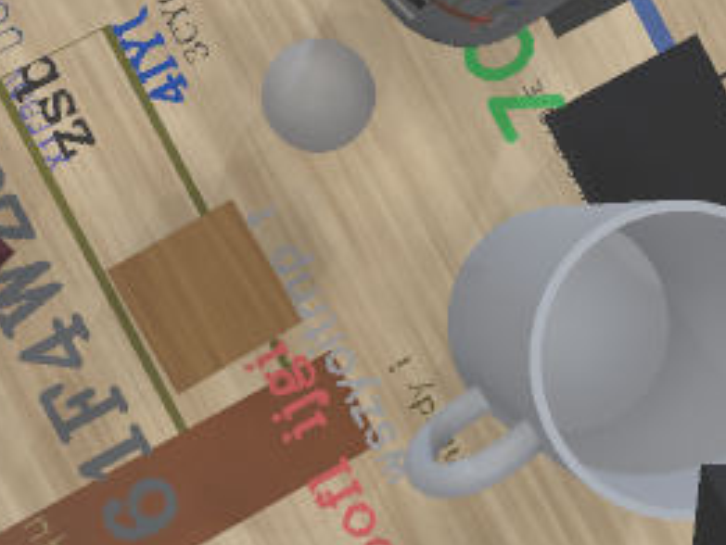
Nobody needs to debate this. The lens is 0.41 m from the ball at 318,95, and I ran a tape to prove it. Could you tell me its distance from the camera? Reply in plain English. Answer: Based on your figure, 0.41 m.
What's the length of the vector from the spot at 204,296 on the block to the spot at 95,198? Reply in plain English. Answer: 0.08 m
